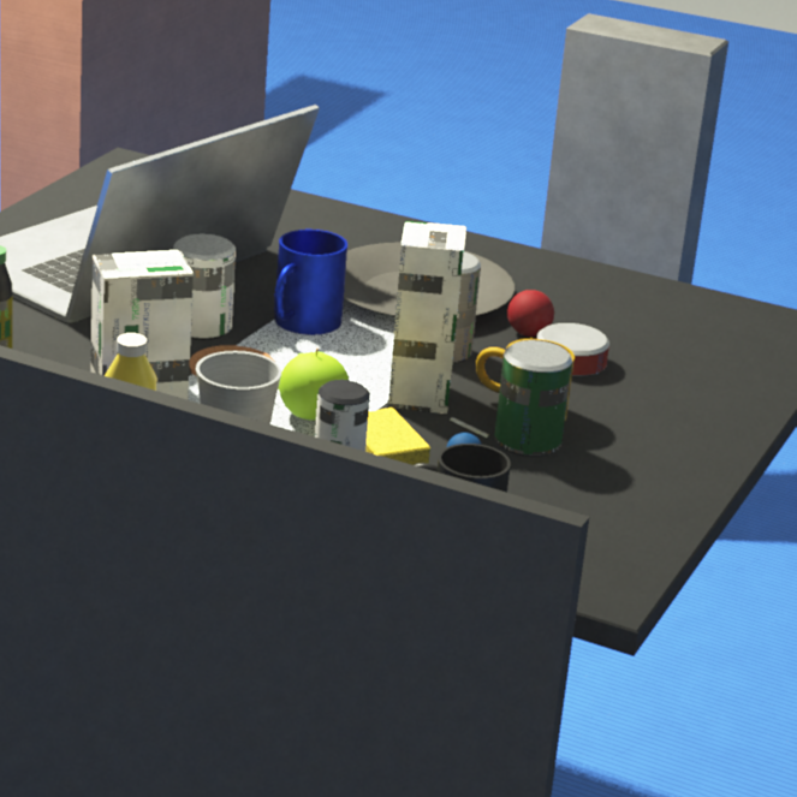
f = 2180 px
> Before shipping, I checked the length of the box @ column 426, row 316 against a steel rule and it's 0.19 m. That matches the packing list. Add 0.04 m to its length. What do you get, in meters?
0.23 m
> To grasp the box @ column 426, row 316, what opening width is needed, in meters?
0.06 m
